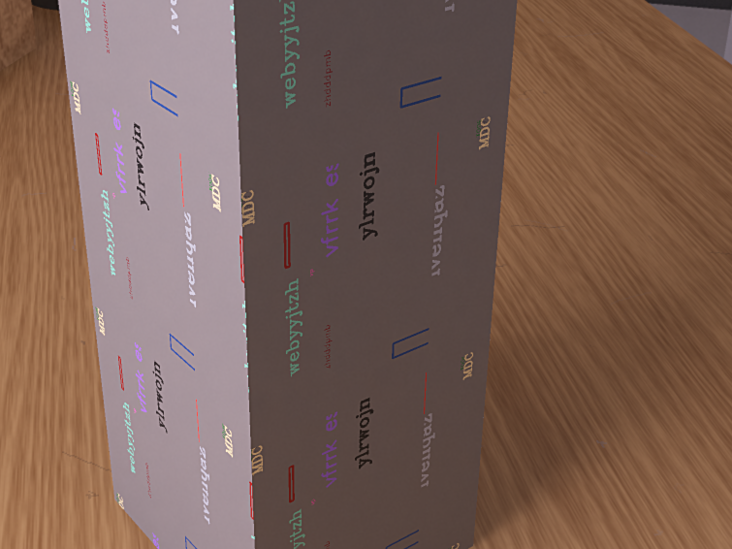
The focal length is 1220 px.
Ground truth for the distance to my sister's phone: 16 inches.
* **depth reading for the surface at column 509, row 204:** 20.1 inches
